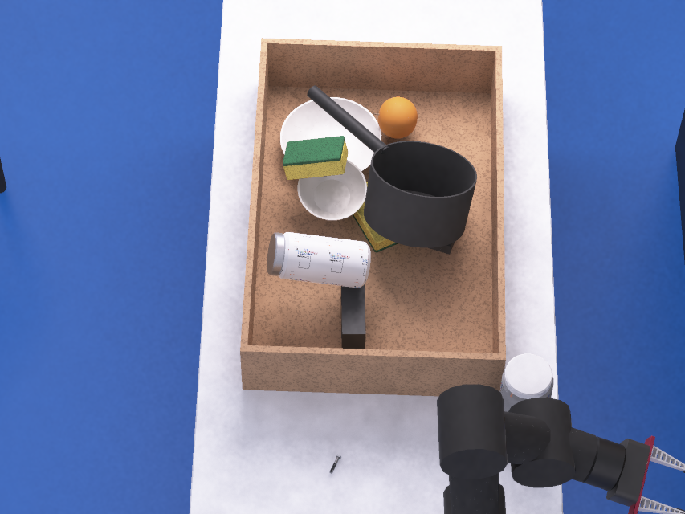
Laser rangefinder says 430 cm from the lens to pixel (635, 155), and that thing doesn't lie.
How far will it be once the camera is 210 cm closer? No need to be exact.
220 cm
